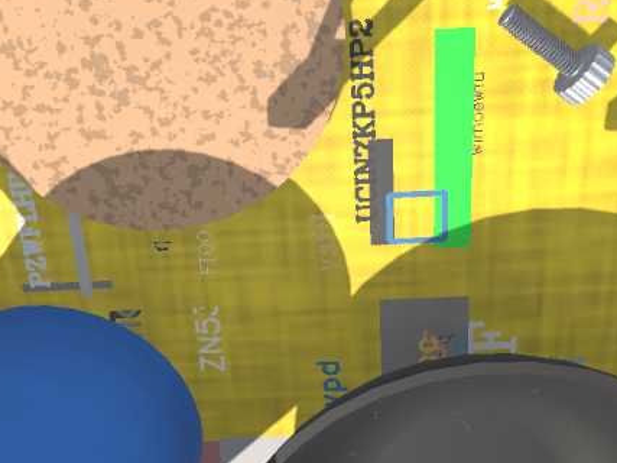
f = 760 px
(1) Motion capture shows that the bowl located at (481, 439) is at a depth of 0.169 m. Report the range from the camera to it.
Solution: 0.169 m
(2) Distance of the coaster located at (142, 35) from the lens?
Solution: about 0.136 m
